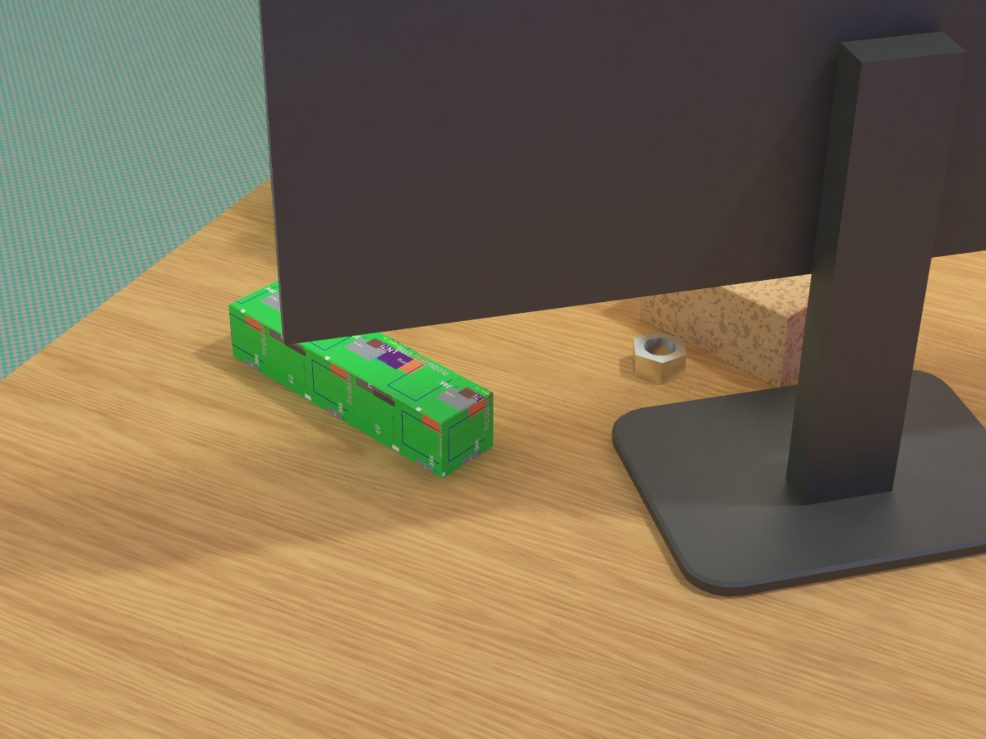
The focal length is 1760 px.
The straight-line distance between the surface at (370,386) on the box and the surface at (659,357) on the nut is 19 centimetres.
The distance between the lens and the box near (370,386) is 104 centimetres.
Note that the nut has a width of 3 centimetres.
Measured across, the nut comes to 3 centimetres.
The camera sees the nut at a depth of 101 centimetres.
